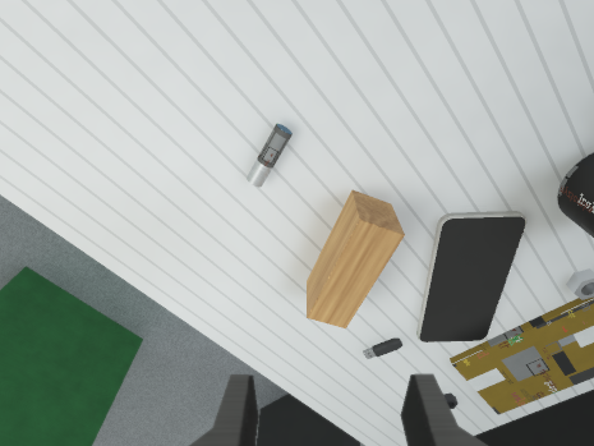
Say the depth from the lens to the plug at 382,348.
39.5 centimeters
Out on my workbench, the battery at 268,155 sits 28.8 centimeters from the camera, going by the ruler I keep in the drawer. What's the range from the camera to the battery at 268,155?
28.8 centimeters
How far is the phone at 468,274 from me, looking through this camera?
34.9 centimeters
